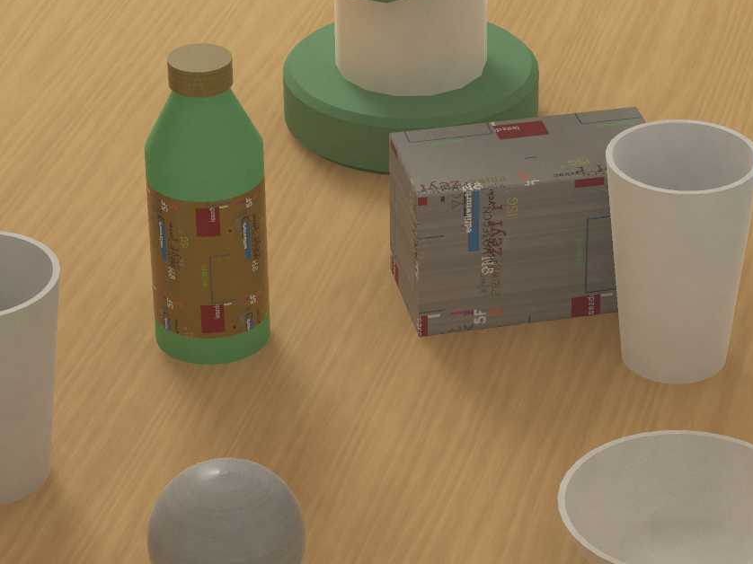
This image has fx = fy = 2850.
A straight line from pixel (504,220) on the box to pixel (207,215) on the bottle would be 0.15 m long.
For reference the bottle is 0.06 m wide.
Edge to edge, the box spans 0.12 m.
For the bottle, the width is 0.06 m.
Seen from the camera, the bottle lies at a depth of 1.45 m.
